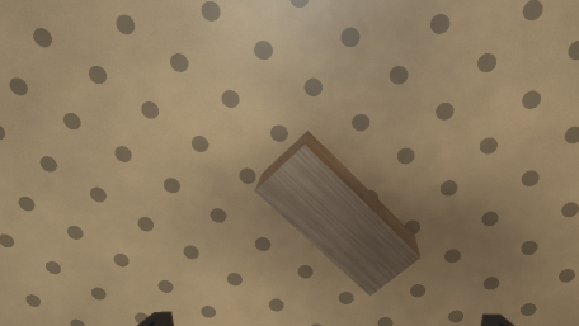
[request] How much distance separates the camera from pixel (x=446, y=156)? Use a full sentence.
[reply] The camera depth at pixel (x=446, y=156) is 24.8 centimetres.
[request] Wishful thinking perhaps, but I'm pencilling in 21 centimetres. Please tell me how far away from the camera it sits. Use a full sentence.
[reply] Relative to the camera, pixel (x=446, y=156) sits at a depth of 24.8 centimetres.
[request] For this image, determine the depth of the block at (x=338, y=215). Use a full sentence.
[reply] The distance between the lens and the block at (x=338, y=215) is 24.1 centimetres.
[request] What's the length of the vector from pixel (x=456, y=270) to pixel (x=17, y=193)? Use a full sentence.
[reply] The vector from pixel (x=456, y=270) to pixel (x=17, y=193) has a length of 24.3 centimetres.
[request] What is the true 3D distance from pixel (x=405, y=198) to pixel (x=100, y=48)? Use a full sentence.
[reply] The direct distance between pixel (x=405, y=198) and pixel (x=100, y=48) works out to 16.7 centimetres.
